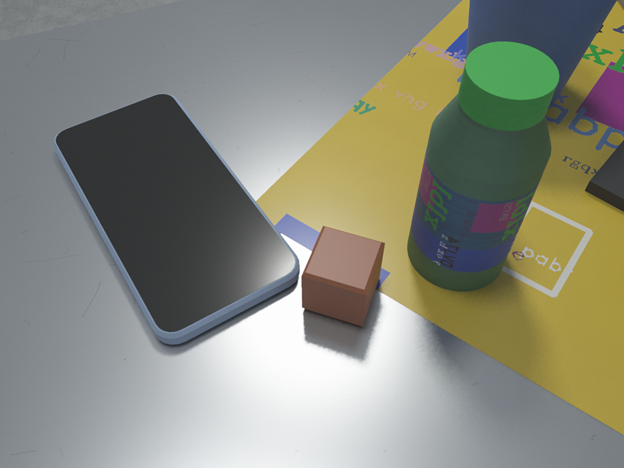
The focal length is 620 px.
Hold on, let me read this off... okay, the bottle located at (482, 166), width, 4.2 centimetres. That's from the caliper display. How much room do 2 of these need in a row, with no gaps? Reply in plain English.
It works out to 8.4 centimetres.
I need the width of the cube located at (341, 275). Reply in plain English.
2.9 centimetres
